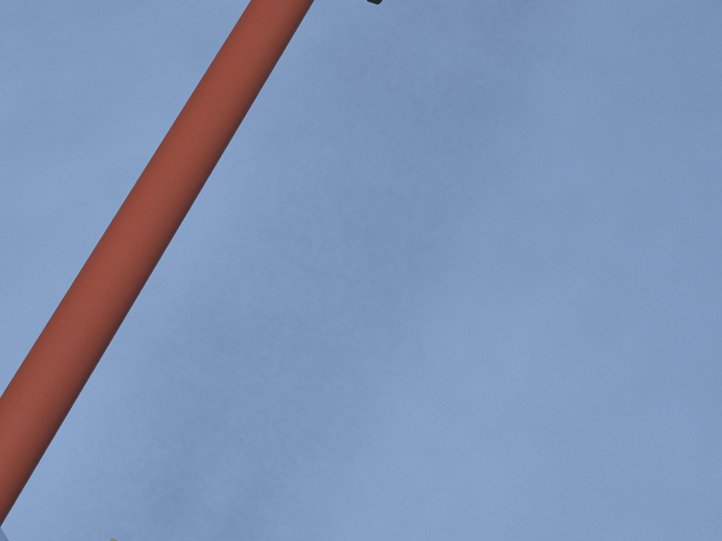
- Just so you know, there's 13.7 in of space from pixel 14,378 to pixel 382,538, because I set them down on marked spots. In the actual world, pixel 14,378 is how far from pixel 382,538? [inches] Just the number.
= 13.7
